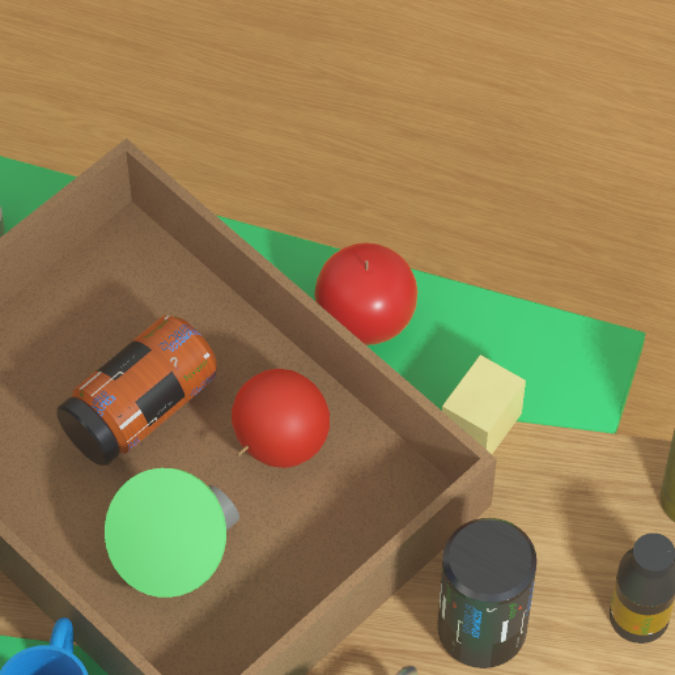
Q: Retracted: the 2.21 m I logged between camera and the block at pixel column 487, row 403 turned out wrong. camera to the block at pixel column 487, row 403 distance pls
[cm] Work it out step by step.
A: Physical size ≈ 5.3 cm
Endpoints: (460, 381), (515, 422)
Apparent size = √((515 − 460)² + (422 − 381)²) = 69 px
Focal length ≈ 2770 px
Depth = focal length × physical size / apparent size = 2770 × 5.3 / 69 = 212.8 cm
